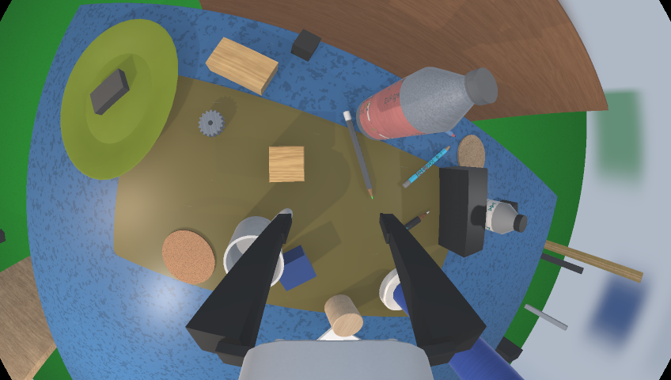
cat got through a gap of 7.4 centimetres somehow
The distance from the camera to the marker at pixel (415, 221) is 38 centimetres.
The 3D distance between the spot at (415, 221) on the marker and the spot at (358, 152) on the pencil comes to 15.4 centimetres.
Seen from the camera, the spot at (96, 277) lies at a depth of 24.5 centimetres.
